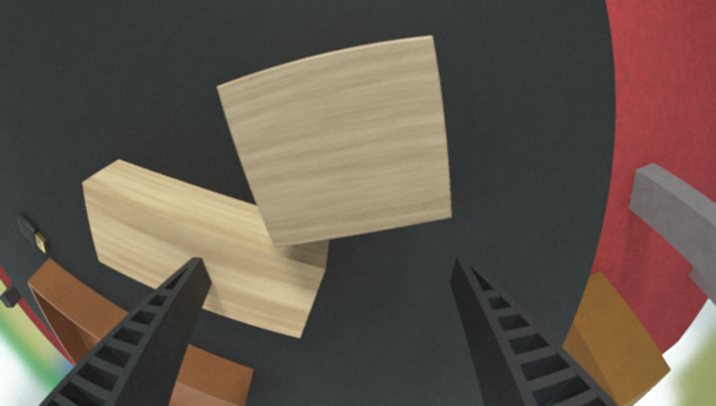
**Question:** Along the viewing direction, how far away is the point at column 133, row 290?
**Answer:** 5.3 inches.

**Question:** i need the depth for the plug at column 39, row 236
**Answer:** 4.4 inches.

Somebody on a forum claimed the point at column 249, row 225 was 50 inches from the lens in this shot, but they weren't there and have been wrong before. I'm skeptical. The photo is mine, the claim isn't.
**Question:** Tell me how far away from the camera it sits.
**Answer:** 3.7 inches.

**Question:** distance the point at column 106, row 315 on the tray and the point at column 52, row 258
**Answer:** 2.8 inches.

